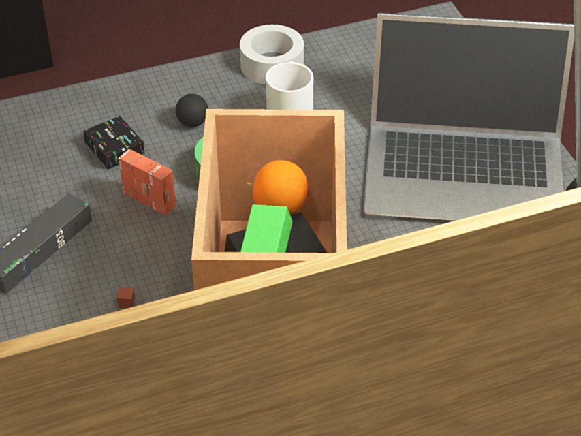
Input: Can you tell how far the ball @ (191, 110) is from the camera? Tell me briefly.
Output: The camera sees the ball @ (191, 110) at a depth of 2.06 m.
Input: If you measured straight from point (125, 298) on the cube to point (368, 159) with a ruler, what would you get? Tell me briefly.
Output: The segment joining point (125, 298) on the cube and point (368, 159) has a length of 0.48 m.
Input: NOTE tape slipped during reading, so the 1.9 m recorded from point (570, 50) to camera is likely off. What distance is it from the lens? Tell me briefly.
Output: Seen from the camera, point (570, 50) lies at a depth of 1.99 m.
